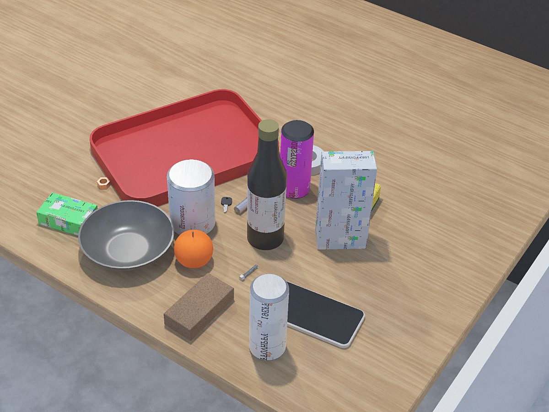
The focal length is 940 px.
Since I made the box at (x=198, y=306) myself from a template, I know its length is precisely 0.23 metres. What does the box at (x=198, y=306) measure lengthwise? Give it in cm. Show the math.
Physical size ~ 23.0 cm, as given
No estimate is needed, so the answer is 23.0 cm.
